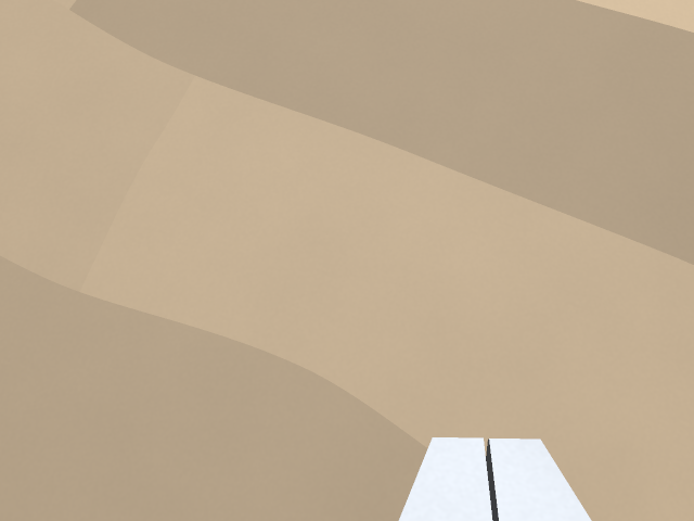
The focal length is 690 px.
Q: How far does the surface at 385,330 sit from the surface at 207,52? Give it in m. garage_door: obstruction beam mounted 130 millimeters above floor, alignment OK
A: 0.072 meters.
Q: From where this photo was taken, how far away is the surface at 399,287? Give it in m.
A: 0.13 meters.
